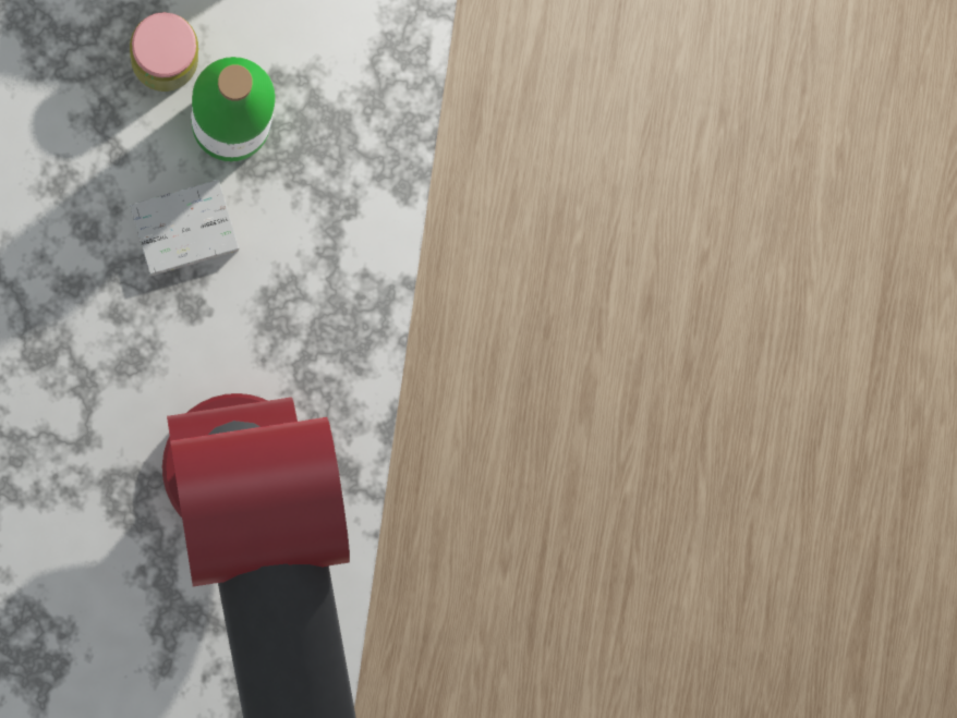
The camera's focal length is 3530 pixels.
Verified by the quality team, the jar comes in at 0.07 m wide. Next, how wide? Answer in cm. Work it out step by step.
Actual size: about 7.0 cm, as given
No estimate is needed, so the answer is 7.0 cm.
